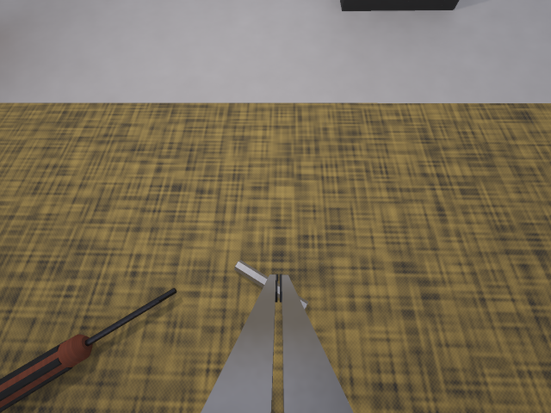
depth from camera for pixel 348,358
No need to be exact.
The camera is 13 cm from pixel 348,358.

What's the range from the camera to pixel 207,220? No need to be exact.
17 cm, roughly.

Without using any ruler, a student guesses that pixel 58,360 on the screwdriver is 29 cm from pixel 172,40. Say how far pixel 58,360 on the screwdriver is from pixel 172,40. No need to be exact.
~168 cm

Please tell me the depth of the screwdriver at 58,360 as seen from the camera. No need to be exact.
About 12 cm from the camera.

